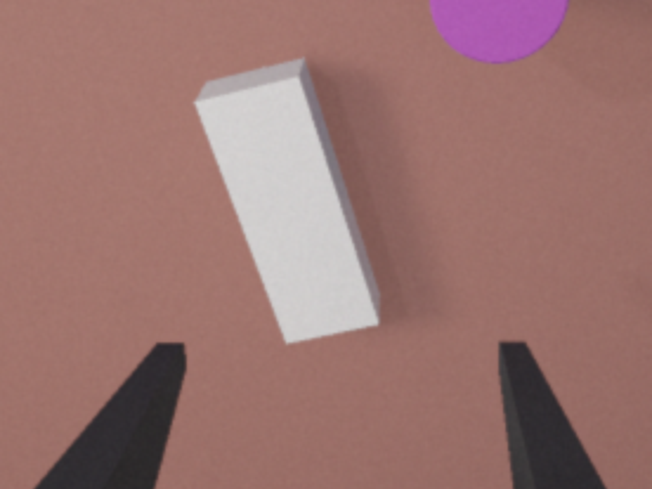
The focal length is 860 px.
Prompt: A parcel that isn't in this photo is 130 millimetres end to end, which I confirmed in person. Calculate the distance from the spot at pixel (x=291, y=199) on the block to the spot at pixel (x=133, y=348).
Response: 113 millimetres

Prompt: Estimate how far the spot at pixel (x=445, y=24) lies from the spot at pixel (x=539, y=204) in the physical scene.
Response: 137 millimetres

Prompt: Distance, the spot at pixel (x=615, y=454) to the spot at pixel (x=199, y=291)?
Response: 200 millimetres

